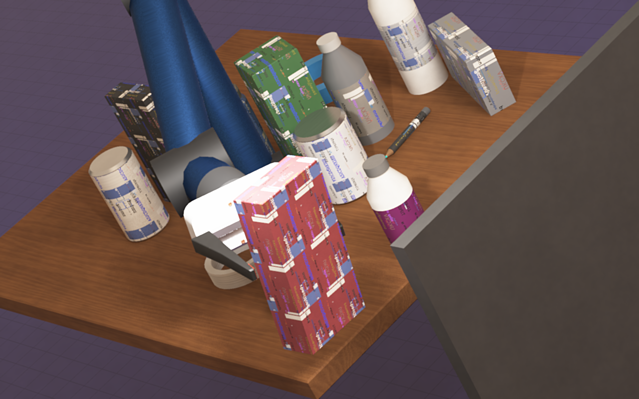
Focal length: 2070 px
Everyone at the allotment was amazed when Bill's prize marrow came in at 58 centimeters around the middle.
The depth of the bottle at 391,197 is 246 centimeters.
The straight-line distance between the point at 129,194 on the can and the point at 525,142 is 85 centimeters.
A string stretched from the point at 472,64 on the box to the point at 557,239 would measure 57 centimeters.
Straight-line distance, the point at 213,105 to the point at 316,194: 42 centimeters.
